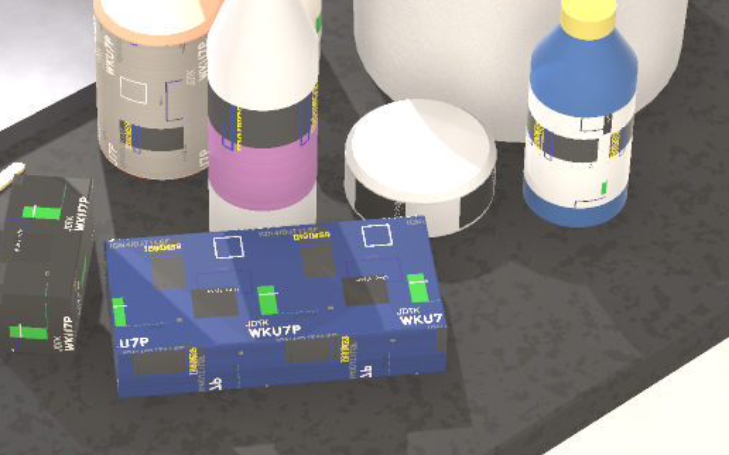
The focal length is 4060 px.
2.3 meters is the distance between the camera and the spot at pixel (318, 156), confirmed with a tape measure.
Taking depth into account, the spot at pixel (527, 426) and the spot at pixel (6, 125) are 0.36 meters apart.
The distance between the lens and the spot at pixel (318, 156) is 2.3 meters.
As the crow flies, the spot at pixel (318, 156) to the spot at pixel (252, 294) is 0.15 meters.
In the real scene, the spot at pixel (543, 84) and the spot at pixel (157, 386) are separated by 0.27 meters, point to point.
